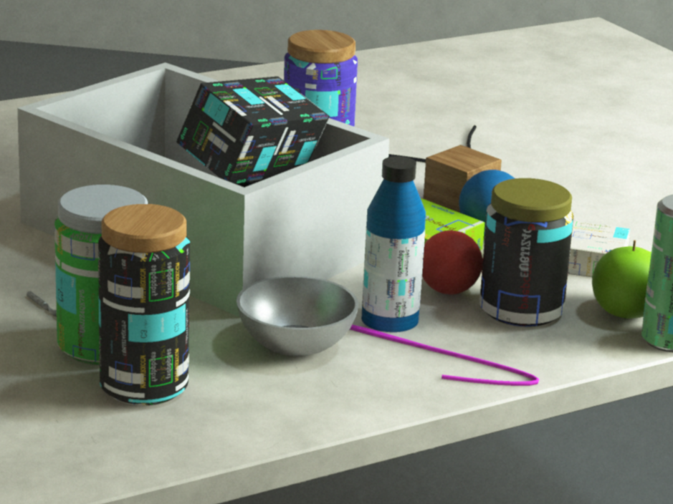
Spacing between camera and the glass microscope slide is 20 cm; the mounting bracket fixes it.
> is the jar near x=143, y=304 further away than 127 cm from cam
Yes.
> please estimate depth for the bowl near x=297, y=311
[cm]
168
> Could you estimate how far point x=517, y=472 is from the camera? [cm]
282
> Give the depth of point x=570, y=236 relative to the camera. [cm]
169
